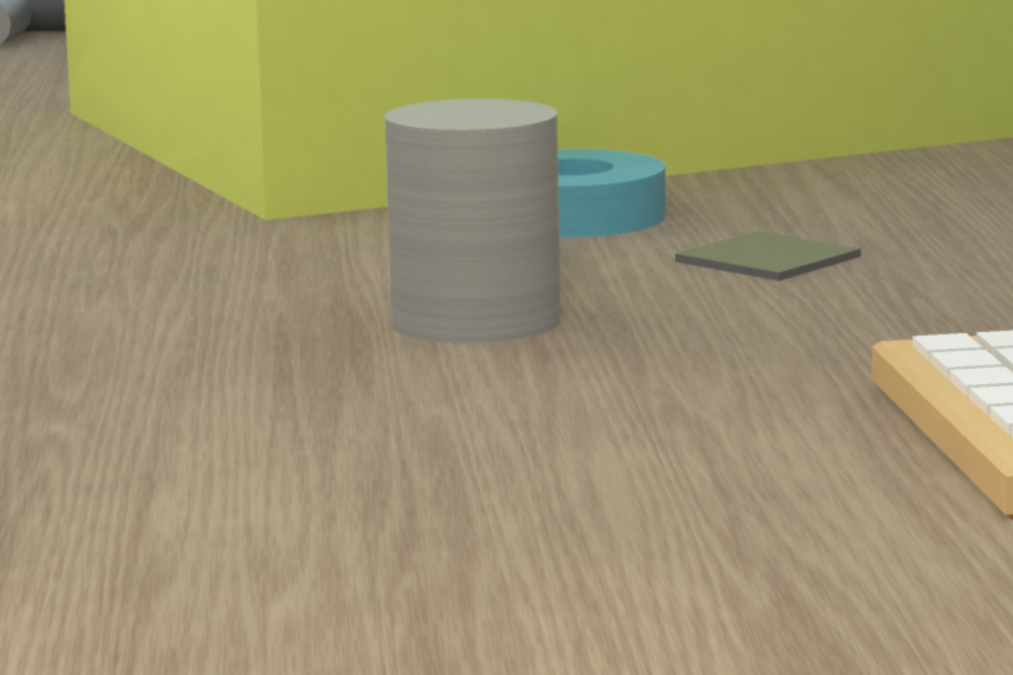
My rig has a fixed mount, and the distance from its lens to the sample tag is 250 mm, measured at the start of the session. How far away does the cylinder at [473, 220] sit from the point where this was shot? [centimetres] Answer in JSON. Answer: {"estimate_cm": 91.1}
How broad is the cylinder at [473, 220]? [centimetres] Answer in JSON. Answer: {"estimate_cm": 5.3}
